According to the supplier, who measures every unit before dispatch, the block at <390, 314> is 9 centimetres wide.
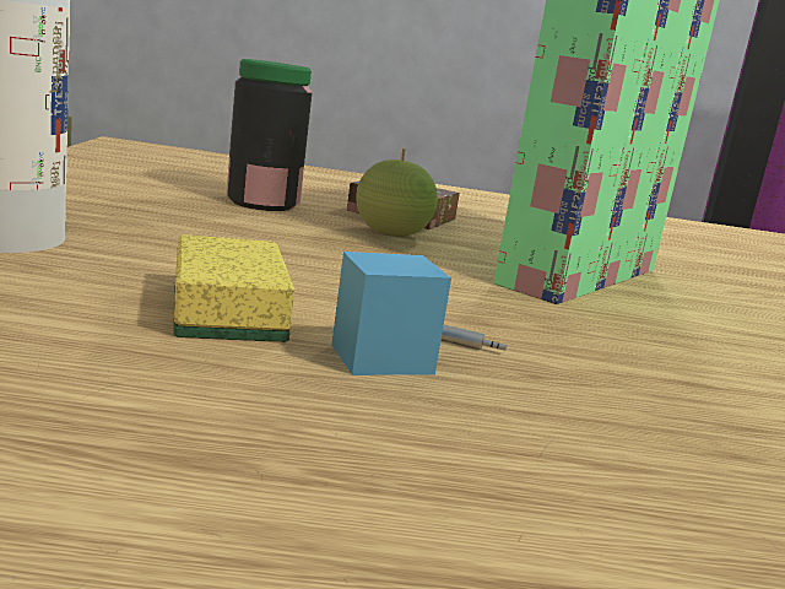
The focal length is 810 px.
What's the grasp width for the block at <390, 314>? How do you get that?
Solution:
Actual span = 9.0 cm (your figure)
There's nothing to calculate: the width is 9.0 cm.
